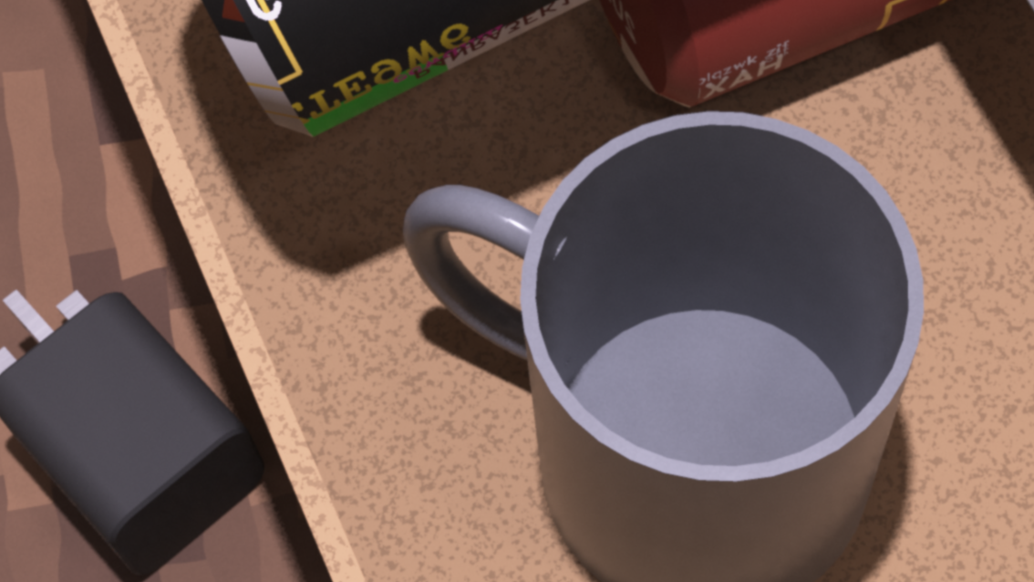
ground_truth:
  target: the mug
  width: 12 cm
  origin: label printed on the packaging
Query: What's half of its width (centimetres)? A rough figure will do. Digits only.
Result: 6
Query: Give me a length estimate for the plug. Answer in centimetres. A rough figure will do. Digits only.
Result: 10
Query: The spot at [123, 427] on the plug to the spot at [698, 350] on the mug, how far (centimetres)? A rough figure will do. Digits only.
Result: 19
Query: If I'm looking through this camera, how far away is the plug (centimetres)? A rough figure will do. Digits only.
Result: 65
